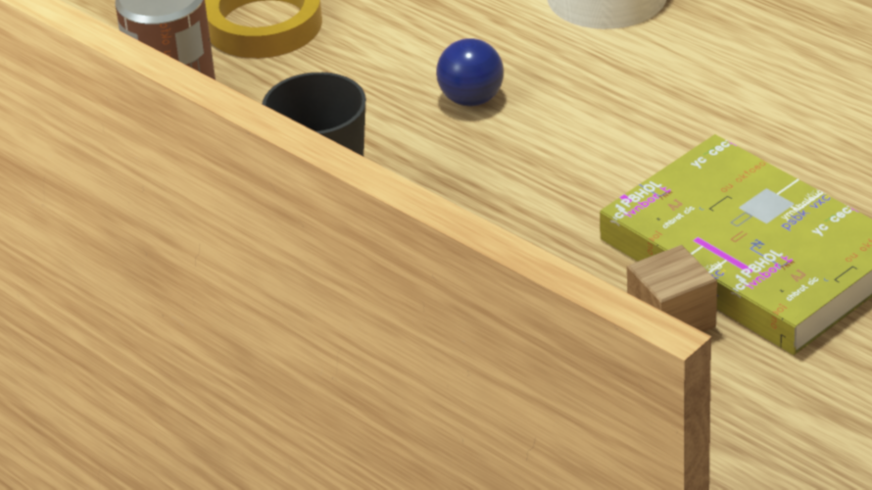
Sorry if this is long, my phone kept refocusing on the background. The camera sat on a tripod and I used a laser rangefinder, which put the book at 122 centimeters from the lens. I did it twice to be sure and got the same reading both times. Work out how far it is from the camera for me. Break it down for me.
Depth = 122.0 cm (from the question)
No estimate is needed, so the answer is 122.0 cm.
